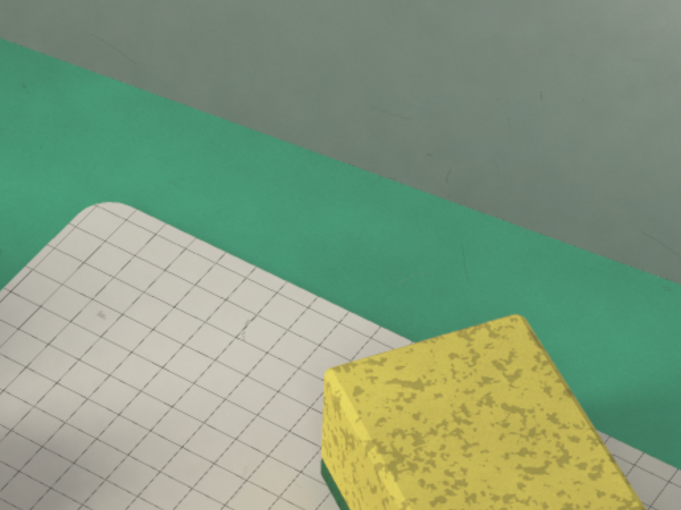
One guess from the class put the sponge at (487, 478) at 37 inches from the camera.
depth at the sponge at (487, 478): 28 inches.
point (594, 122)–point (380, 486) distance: 20 inches.
